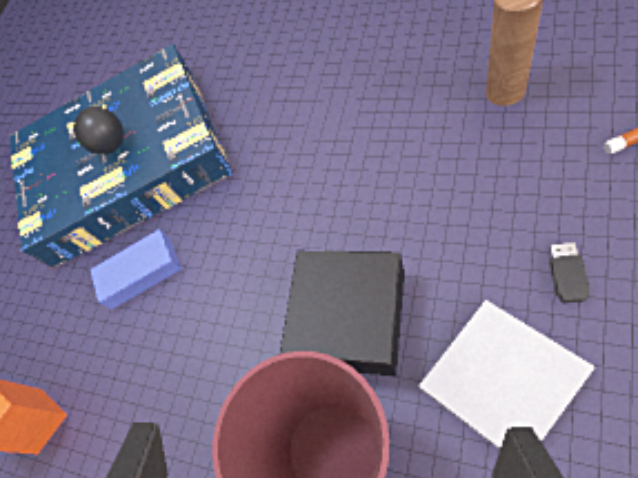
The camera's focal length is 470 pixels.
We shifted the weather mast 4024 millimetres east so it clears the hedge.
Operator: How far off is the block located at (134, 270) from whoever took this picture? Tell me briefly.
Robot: 384 millimetres from the camera.
